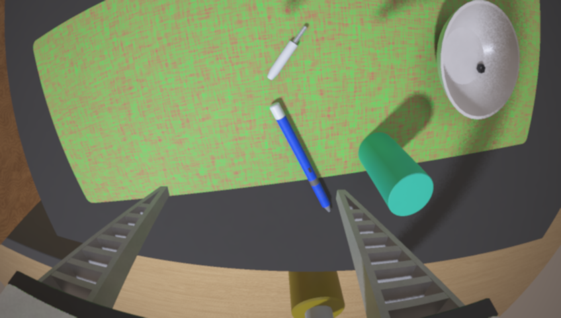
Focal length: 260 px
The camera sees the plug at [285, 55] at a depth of 20.2 centimeters.
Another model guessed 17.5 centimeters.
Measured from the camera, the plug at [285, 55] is 20.2 centimeters away.
